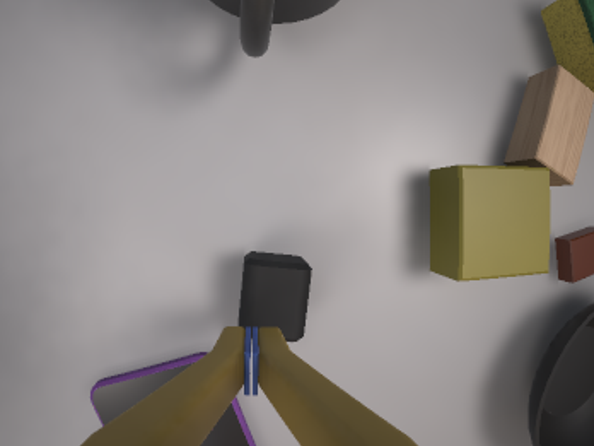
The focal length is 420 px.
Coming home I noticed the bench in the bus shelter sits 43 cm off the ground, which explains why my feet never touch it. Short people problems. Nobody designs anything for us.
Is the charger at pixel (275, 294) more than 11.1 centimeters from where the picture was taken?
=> Yes
